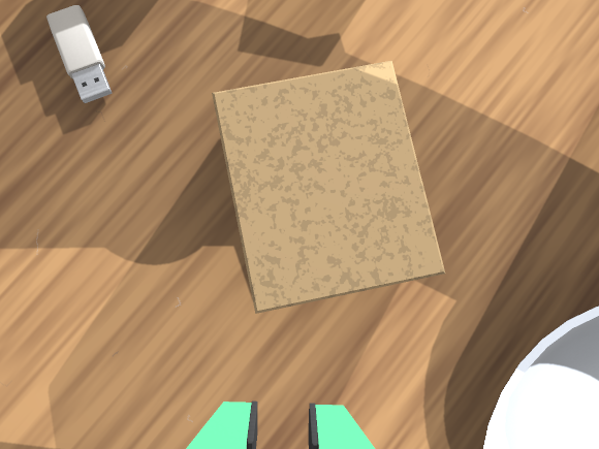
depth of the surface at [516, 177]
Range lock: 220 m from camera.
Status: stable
It looks closer to 220 mm, so I'd double-check that 220 m.
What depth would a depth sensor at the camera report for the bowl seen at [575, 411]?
205 mm
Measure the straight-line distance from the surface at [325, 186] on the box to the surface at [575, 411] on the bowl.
136 mm
